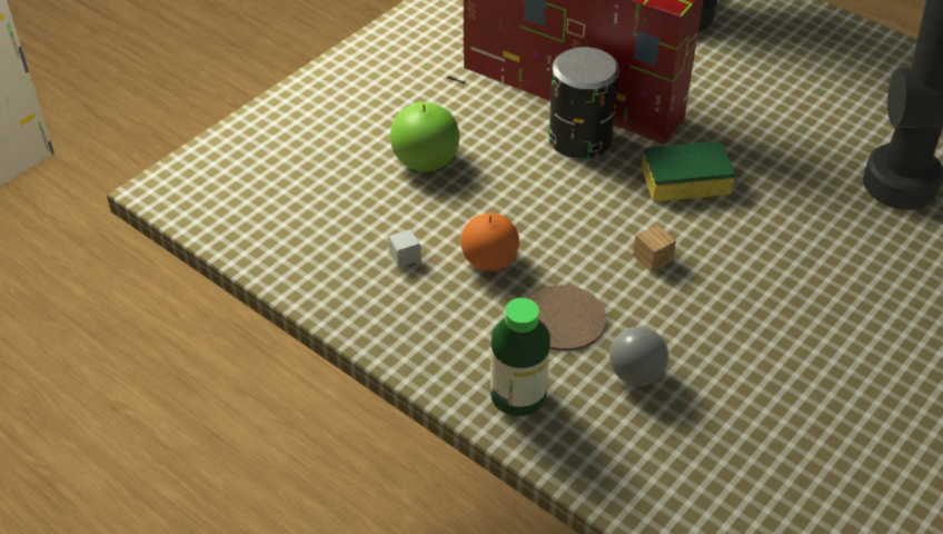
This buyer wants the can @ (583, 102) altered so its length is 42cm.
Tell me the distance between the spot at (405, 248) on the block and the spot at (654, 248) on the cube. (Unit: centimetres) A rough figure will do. 26
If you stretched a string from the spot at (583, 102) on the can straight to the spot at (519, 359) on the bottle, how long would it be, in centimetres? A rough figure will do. 37
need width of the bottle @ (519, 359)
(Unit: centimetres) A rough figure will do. 5
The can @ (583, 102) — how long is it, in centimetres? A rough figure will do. 13
